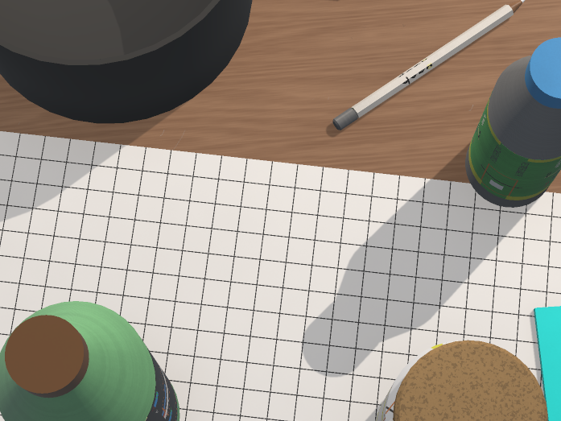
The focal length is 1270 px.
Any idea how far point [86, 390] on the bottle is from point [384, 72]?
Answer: about 31.1 centimeters
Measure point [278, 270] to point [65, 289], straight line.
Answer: about 11.9 centimeters
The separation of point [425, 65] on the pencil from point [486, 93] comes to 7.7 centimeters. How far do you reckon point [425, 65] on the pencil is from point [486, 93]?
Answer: 7.7 centimeters
